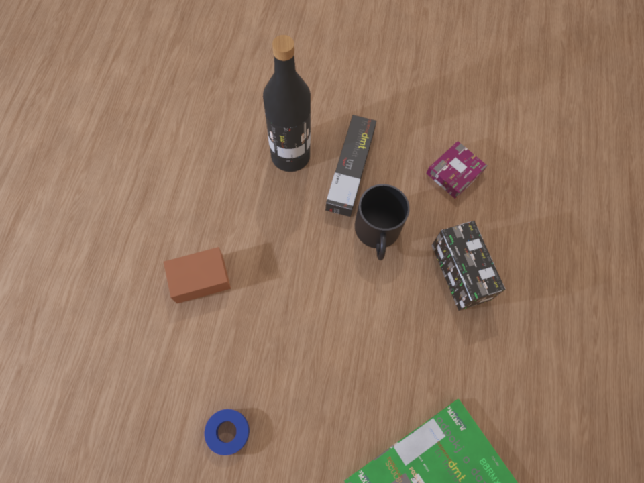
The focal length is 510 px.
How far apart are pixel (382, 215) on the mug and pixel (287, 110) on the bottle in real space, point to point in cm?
My estimate is 27.1 cm.
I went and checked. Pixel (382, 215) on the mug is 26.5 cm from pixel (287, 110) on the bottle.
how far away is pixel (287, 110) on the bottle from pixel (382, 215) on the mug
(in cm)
It's 26.5 cm, as stated.
